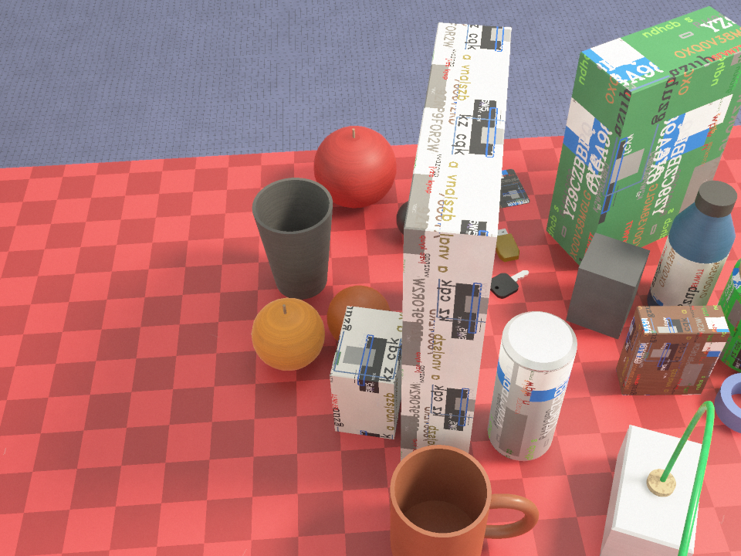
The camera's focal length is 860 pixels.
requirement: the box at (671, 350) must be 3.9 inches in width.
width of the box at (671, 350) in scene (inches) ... 3.1
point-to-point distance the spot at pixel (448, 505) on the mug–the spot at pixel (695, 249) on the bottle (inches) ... 11.5
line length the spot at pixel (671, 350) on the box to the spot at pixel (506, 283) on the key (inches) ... 7
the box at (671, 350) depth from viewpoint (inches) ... 26.9
